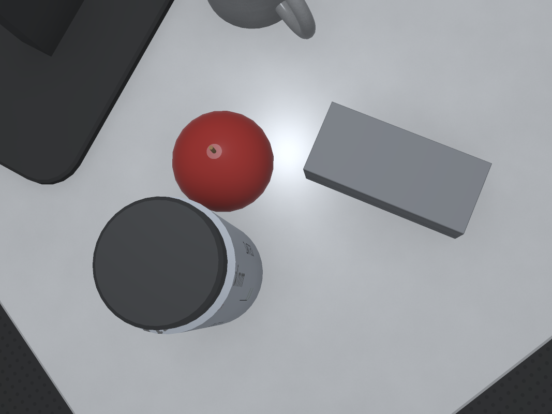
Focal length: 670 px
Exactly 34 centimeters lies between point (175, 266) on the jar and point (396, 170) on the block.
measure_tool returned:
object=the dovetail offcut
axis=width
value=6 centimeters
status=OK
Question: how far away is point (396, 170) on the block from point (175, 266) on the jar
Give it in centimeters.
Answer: Based on your figure, 34 centimeters.

